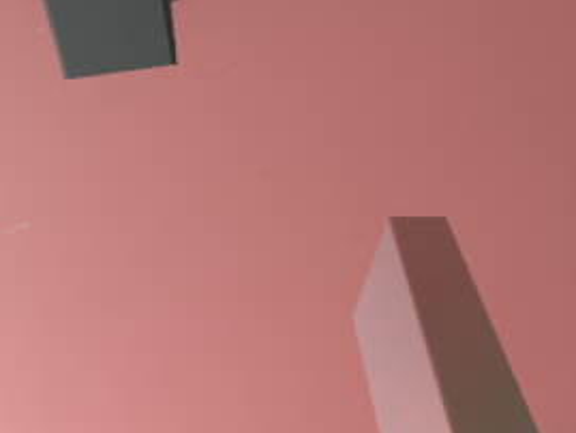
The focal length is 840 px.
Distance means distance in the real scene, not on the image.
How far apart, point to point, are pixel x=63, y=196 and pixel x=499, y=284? 15.1 centimetres
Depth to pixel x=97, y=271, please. 26.5 centimetres
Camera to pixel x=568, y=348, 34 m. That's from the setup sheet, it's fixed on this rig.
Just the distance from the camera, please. That 34 m doesn't fit this picture. I'd estimate 34 centimetres.
